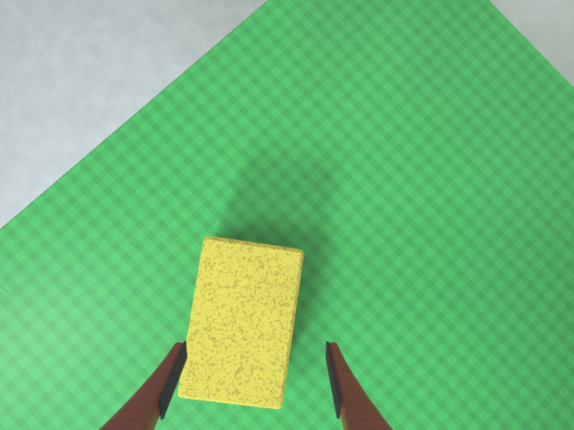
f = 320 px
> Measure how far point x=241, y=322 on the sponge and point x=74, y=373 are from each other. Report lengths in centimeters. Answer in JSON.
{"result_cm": 13.2}
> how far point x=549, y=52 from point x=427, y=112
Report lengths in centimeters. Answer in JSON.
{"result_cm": 34.8}
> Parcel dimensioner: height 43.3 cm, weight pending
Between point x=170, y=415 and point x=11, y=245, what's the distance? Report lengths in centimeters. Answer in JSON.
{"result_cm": 16.7}
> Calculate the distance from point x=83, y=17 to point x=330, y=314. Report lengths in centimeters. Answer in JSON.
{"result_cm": 137.3}
